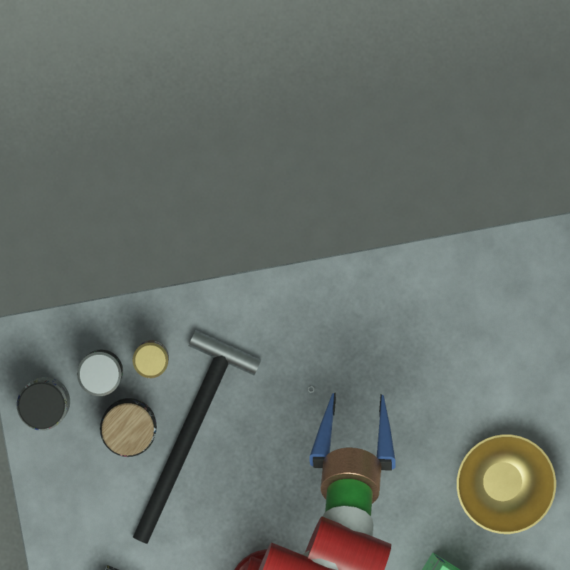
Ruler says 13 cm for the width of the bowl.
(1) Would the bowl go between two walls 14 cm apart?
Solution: yes
